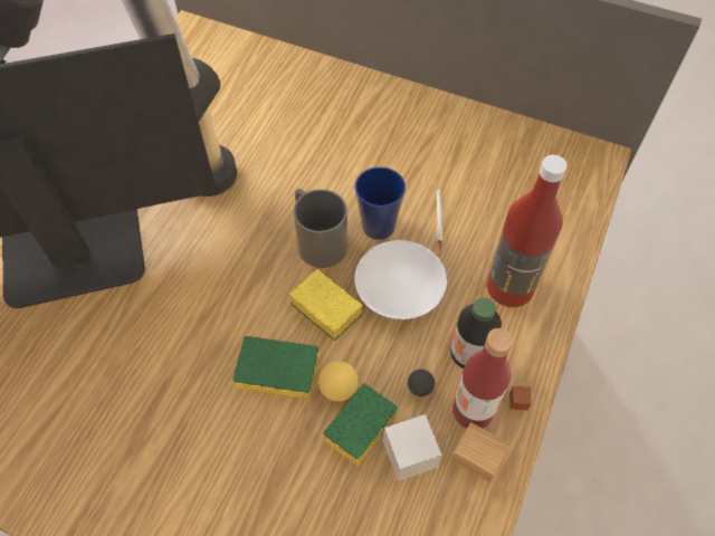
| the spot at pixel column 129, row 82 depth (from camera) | 917 mm |
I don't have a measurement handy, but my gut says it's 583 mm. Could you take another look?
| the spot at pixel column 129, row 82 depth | 917 mm |
